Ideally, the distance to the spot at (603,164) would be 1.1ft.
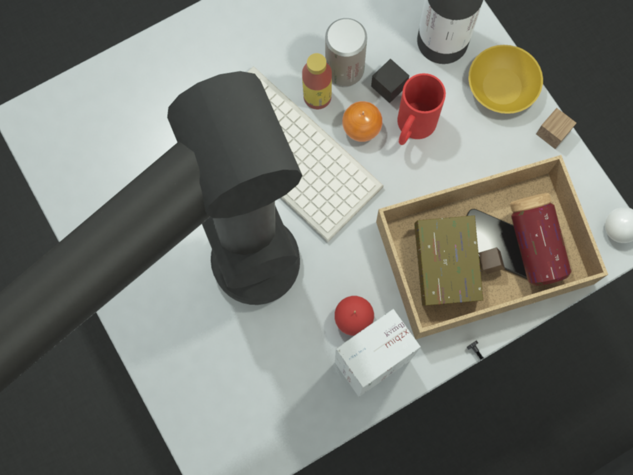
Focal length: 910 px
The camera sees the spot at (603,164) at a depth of 7ft.
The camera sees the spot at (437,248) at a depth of 4.5ft.
